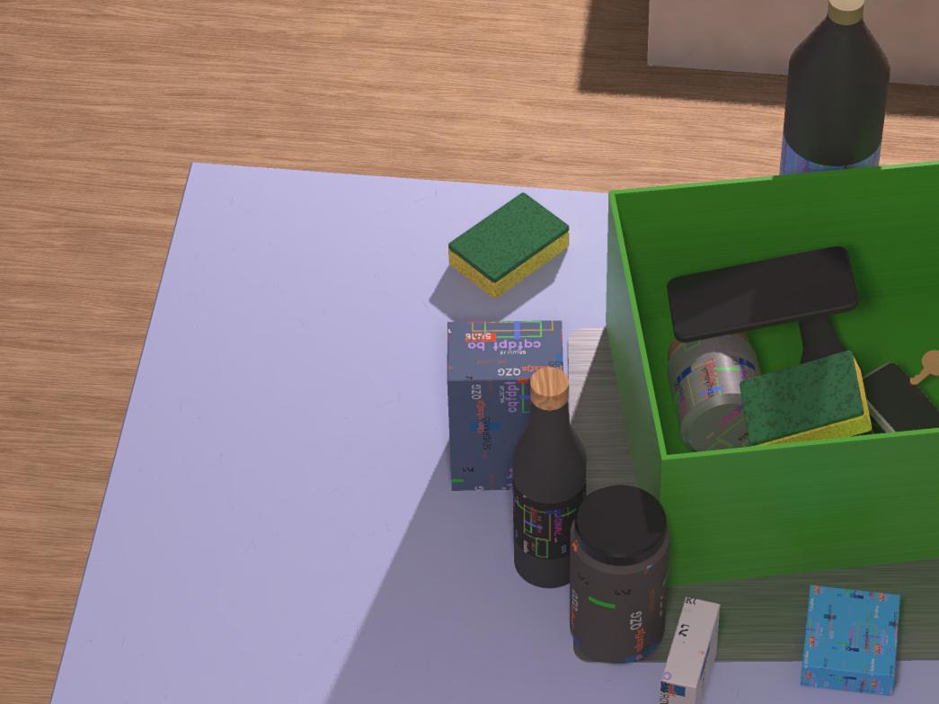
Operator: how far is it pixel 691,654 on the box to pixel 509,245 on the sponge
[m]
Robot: 0.51 m
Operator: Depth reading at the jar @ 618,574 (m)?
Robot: 2.22 m
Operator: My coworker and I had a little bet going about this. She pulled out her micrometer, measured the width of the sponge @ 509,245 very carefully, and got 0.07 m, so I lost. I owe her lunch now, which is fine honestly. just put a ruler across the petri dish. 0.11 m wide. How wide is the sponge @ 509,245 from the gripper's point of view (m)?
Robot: 0.07 m
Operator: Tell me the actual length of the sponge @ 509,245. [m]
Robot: 0.1 m
